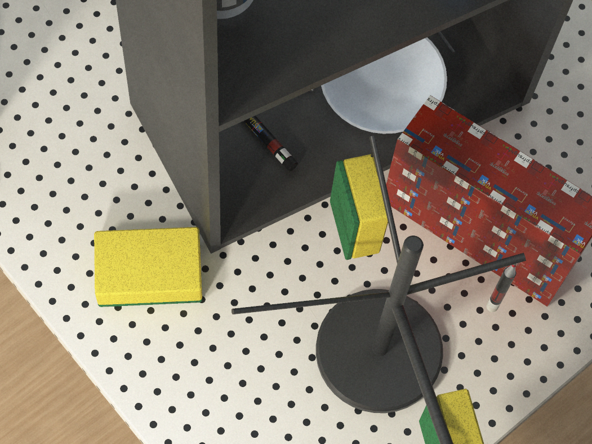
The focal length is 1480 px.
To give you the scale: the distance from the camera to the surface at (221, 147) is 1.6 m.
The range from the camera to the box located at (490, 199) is 1.43 m.
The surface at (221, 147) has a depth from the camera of 1.6 m.
